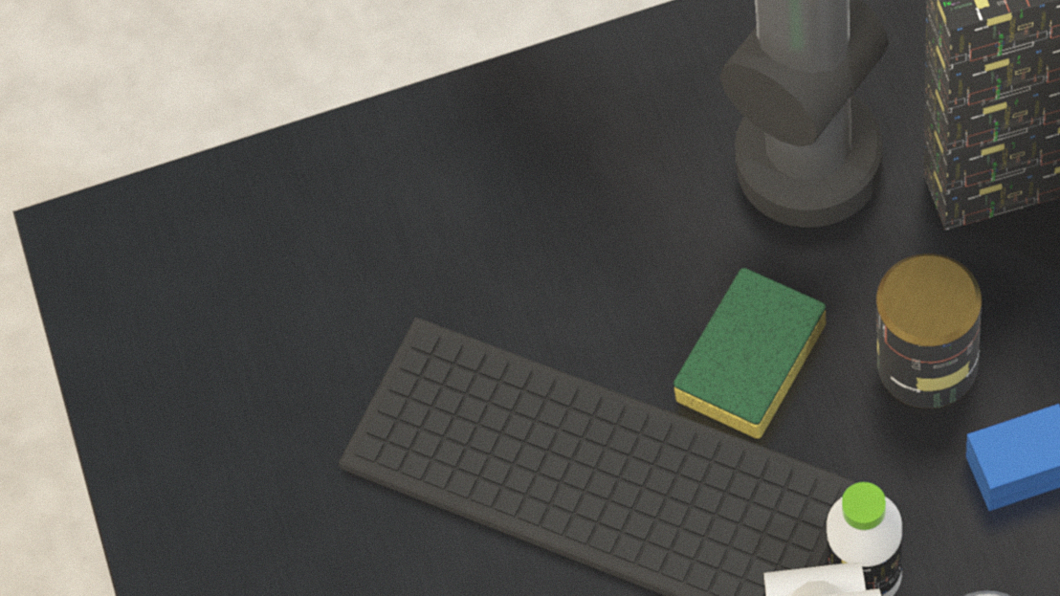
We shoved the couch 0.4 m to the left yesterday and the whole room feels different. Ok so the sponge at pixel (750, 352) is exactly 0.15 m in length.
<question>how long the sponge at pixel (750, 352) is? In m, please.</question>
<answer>0.15 m.</answer>
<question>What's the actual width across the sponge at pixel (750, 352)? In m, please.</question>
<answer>About 0.1 m.</answer>
